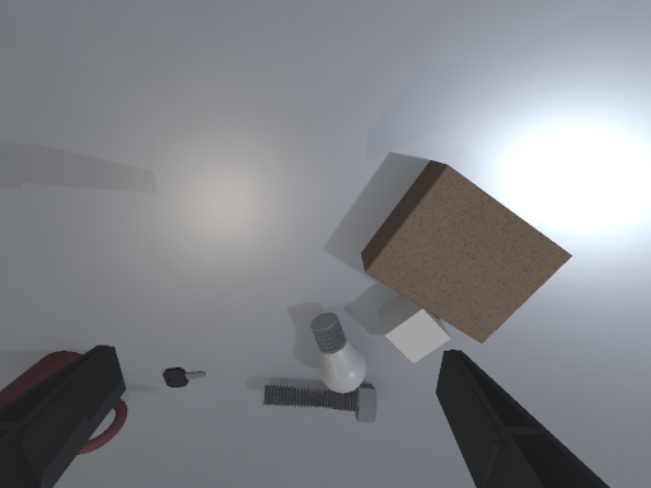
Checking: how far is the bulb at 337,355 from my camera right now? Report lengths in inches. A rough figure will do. 10 inches
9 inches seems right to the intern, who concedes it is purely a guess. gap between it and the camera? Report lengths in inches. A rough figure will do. 10 inches
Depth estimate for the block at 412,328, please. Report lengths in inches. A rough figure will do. 10 inches
